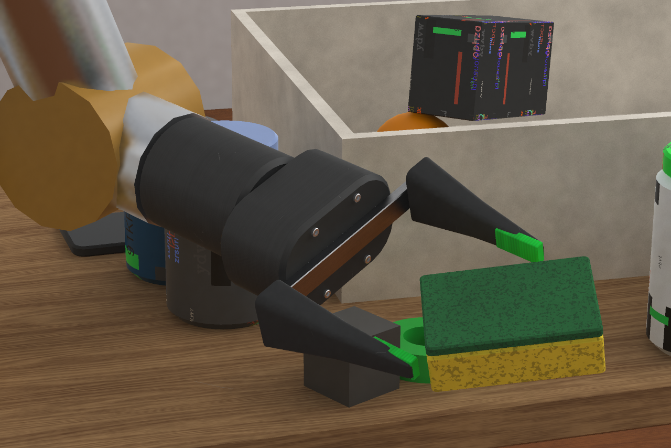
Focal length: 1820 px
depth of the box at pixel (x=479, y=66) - 1.409 m.
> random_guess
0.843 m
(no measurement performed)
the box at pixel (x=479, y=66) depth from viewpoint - 1.409 m.
